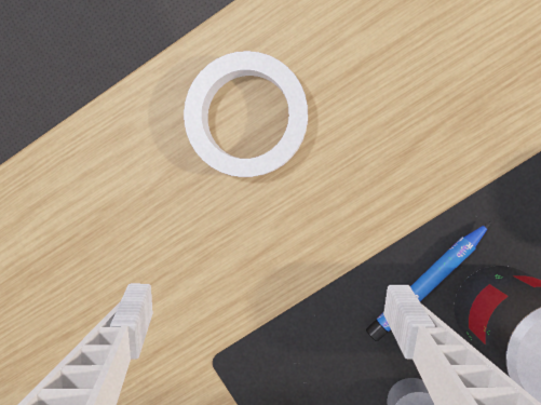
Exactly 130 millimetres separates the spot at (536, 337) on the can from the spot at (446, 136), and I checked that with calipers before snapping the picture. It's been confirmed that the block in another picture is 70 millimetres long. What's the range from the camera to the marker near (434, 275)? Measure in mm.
That's 281 millimetres.

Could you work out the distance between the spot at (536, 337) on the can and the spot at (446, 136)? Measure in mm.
Straight line: 130 millimetres.

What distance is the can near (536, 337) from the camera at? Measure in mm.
The depth is 208 millimetres.

